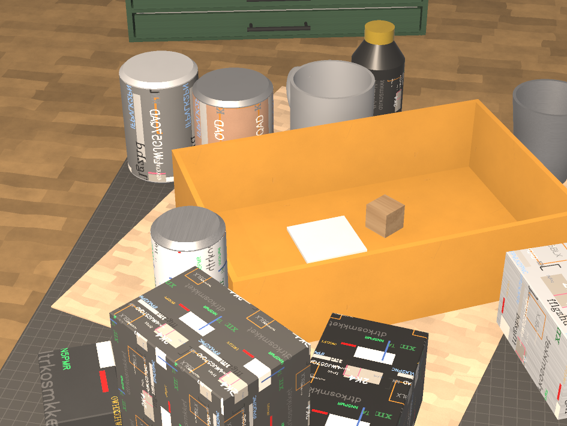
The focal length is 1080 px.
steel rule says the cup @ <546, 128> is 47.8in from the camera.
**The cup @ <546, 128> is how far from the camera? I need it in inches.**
47.8

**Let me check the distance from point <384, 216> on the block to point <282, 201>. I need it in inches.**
5.3

